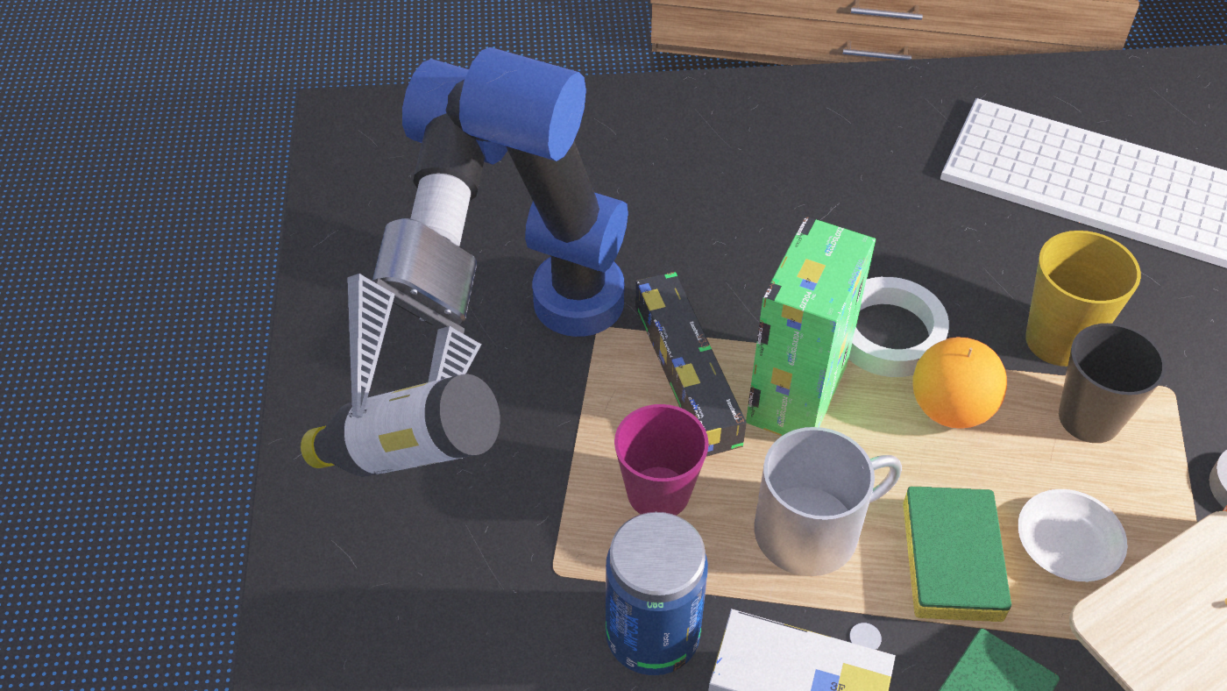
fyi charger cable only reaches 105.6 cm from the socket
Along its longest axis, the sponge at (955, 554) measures 11.3 cm.
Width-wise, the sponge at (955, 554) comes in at 7.7 cm.
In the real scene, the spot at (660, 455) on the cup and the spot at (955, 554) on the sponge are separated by 25.8 cm, point to point.
